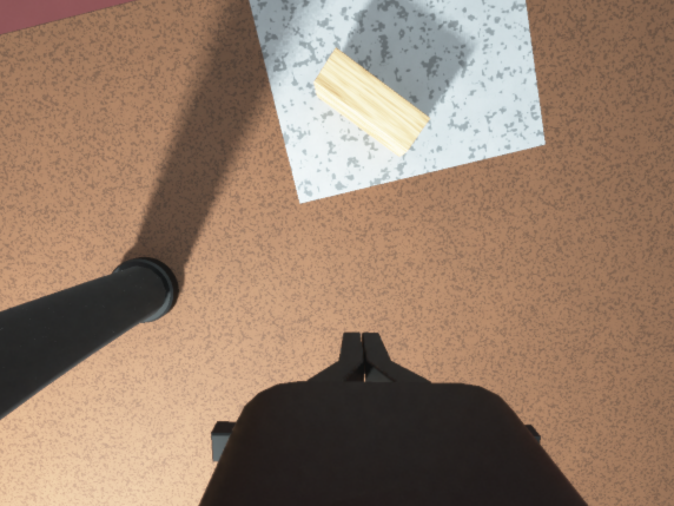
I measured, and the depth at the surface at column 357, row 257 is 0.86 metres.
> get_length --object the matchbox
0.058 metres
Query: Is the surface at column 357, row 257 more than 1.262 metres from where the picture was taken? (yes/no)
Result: No.
